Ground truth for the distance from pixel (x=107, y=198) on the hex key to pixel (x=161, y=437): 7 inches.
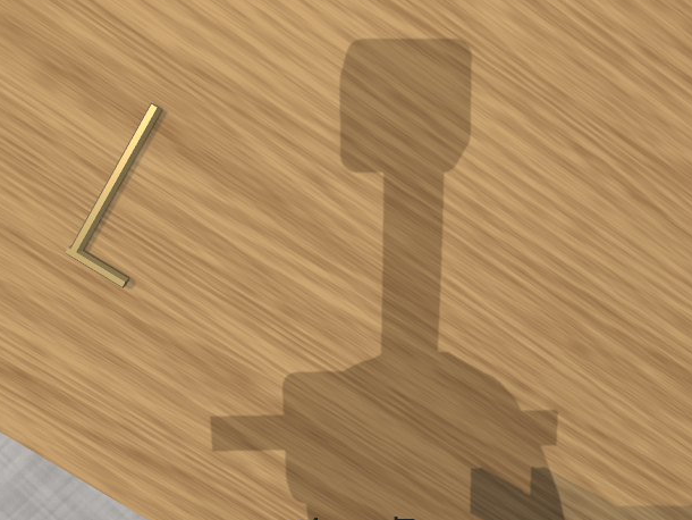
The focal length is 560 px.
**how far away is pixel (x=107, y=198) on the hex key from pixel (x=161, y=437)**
7 inches

